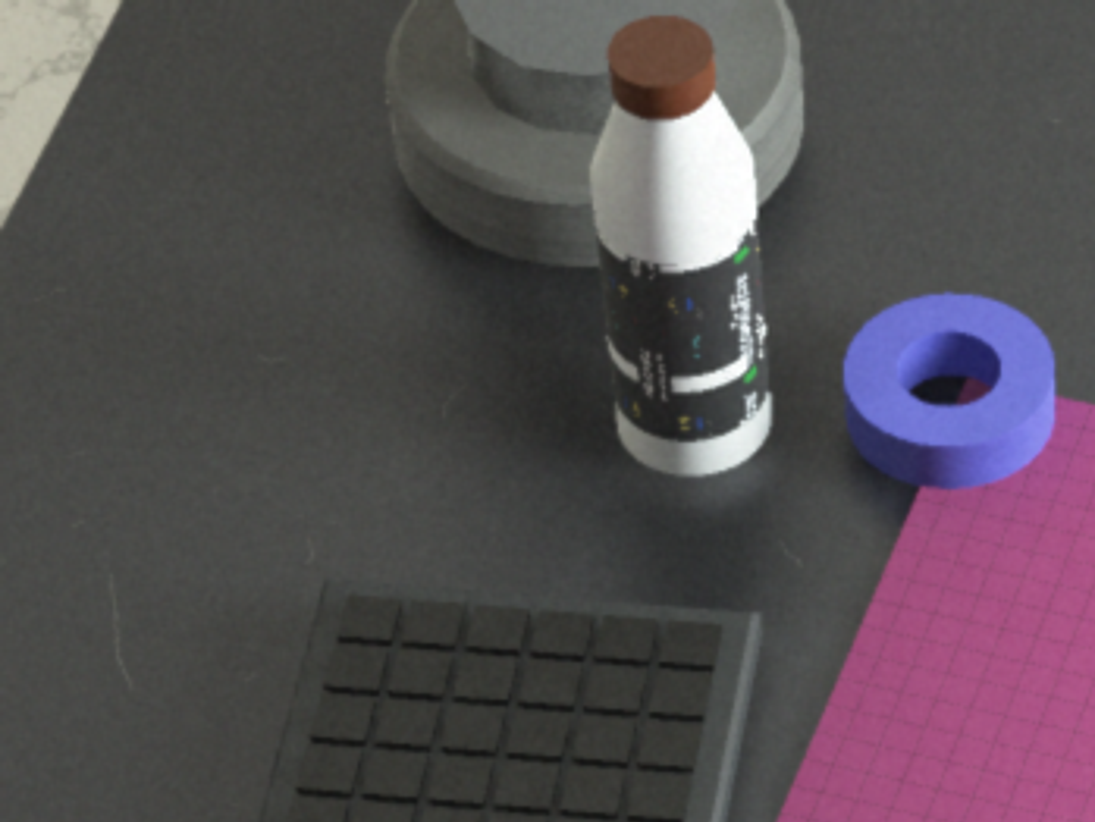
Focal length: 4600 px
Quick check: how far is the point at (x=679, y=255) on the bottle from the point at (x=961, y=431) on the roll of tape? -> Around 0.11 m.
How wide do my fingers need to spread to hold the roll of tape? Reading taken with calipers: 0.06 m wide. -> 0.06 m.
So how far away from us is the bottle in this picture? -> Around 1.27 m.
